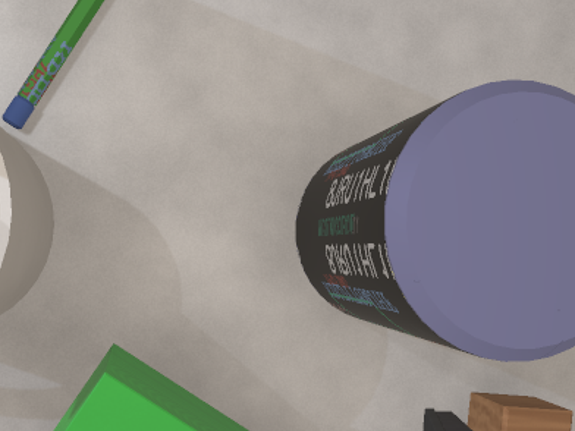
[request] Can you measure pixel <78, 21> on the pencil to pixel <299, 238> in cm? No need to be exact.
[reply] 12 centimetres
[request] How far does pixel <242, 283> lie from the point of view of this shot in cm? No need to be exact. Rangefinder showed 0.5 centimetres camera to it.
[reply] About 27 centimetres, going by the photo. Is 0.5 centimetres a typo?
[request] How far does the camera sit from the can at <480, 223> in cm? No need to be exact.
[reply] 18 centimetres
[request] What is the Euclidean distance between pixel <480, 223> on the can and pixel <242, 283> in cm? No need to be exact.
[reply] 12 centimetres
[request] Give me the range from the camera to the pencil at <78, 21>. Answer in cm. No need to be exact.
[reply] 26 centimetres
